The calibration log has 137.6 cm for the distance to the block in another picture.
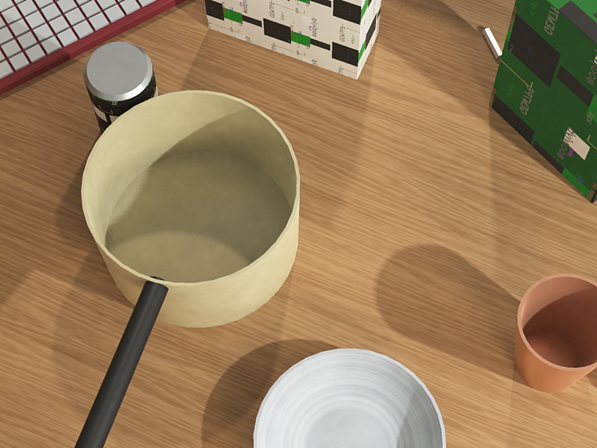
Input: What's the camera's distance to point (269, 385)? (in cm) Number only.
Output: 114.6
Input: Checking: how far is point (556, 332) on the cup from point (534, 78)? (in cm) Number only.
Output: 24.4
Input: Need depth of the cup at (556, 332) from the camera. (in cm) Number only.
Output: 115.9
